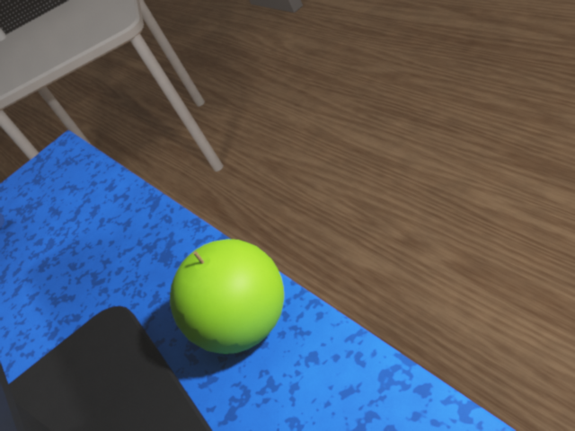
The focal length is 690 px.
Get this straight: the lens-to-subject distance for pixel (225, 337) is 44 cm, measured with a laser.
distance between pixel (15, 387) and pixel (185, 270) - 19 cm
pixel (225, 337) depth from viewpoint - 44 cm
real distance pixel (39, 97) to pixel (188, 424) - 256 cm
